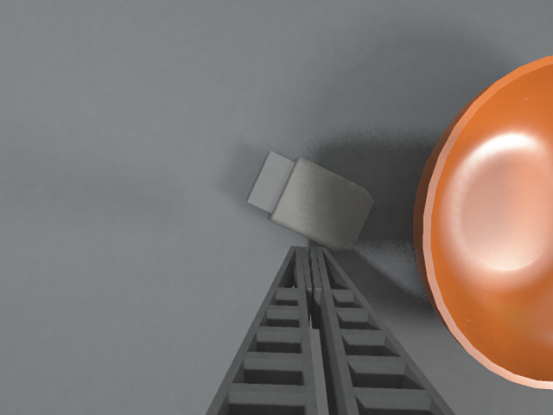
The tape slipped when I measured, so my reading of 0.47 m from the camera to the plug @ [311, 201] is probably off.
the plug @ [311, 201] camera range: 0.163 m
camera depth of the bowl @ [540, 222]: 0.191 m
